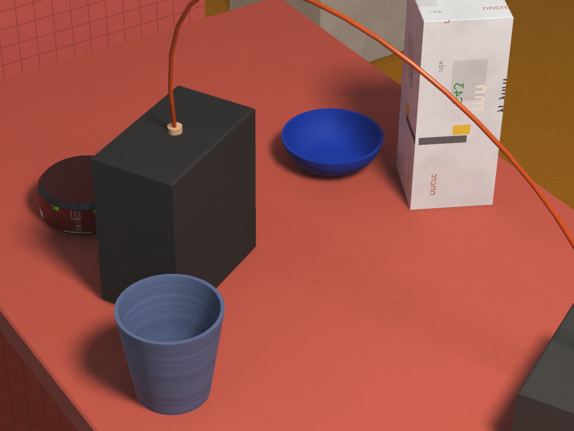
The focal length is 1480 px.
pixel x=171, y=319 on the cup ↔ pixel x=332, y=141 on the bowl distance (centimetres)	34.8
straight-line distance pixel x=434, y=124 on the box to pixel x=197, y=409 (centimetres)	34.6
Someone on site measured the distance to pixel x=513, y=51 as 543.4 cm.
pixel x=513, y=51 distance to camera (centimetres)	543.4
